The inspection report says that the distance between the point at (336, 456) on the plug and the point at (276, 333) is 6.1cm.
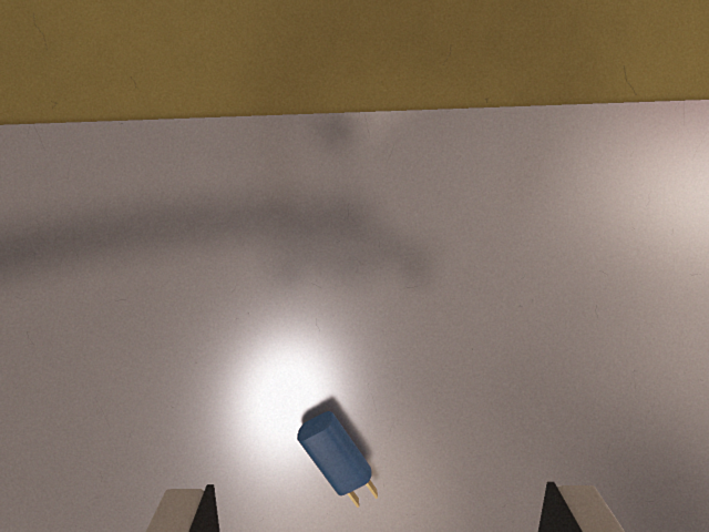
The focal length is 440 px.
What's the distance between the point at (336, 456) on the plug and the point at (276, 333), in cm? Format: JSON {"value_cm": 6.1}
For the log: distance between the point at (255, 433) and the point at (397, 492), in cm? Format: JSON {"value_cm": 7.6}
